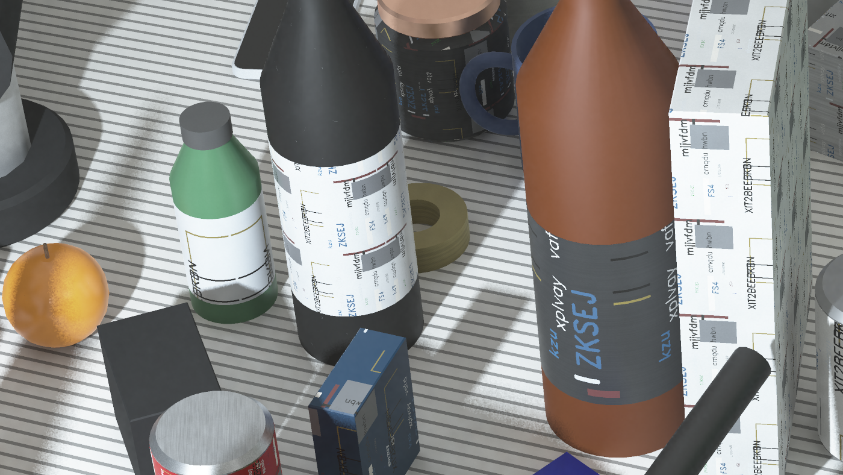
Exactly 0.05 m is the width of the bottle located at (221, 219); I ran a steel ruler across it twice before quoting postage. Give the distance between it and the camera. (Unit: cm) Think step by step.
Physical size ≈ 5.0 cm (given)
Edge pixels: (176, 219), (264, 205)
Size in the image = √((264 − 176)² + (219 − 205)²) = 89 px
Focal length ≈ 3150 px
Depth = focal length × physical size / size in the image = 3150 × 5.0 / 89 = 177.0 cm
